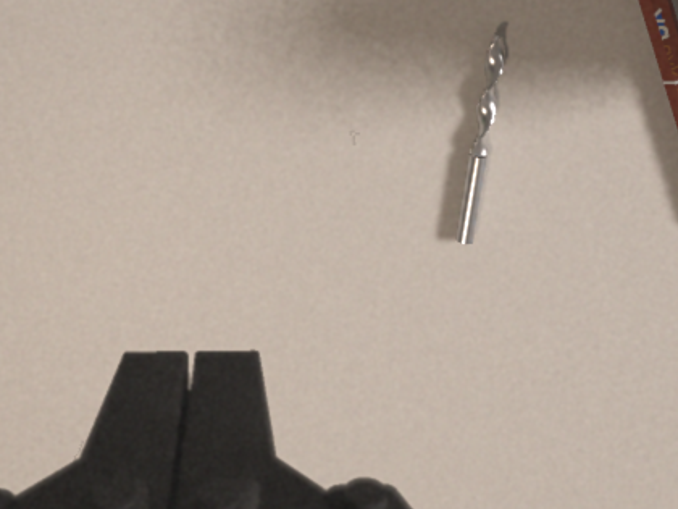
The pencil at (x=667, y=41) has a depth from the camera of 8.8 inches.
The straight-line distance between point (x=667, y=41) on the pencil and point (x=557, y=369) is 3.8 inches.
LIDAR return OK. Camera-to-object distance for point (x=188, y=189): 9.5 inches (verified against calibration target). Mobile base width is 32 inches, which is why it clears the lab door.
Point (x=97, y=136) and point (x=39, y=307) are 2.2 inches apart.
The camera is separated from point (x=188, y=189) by 9.5 inches.
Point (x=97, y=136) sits 9.2 inches from the camera.
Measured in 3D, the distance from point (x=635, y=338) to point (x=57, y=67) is 6.9 inches.
